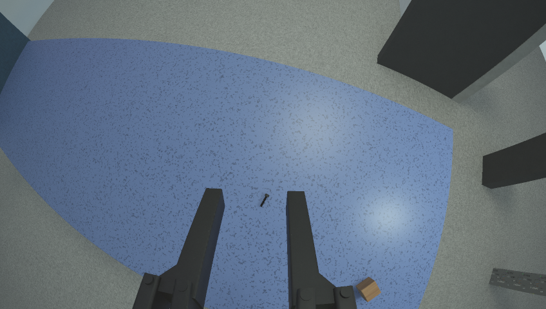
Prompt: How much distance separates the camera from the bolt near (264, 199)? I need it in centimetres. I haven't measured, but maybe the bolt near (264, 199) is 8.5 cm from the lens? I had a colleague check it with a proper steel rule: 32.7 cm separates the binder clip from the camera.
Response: 37.9

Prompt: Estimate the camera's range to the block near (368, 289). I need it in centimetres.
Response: 31.5

